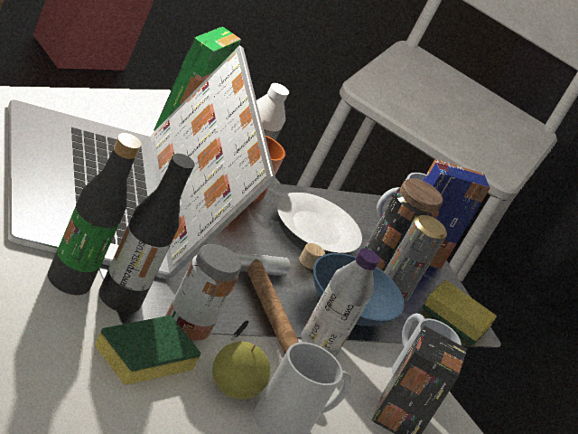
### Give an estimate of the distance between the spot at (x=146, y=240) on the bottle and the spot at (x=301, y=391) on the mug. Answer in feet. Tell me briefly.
Around 0.9 ft.

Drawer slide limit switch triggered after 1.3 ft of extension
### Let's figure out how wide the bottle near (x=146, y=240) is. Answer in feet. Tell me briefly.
Maybe 0.2 ft.

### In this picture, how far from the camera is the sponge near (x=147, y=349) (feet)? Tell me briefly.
Somewhere near 5.9 ft.

